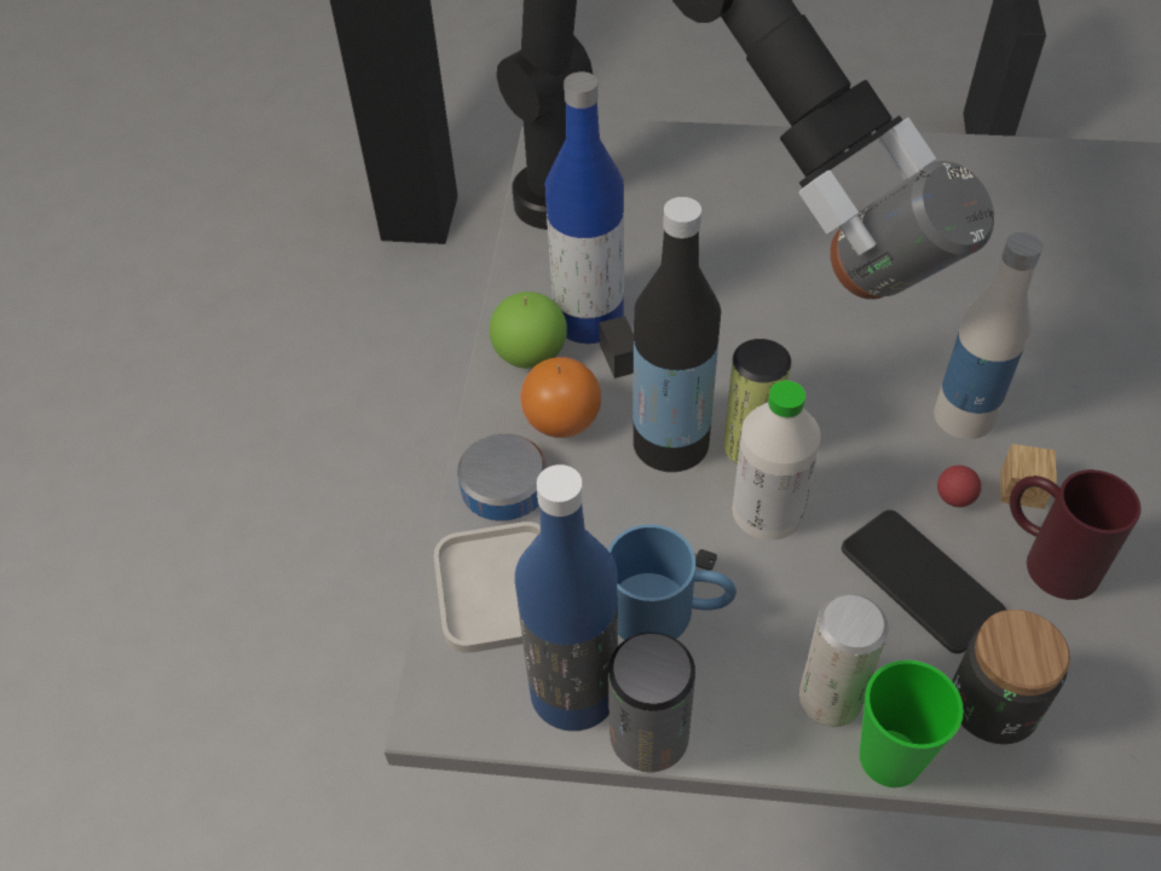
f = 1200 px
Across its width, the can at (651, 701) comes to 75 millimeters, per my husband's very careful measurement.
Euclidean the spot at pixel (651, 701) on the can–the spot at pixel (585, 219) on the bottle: 580 millimeters
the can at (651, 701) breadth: 75 millimeters
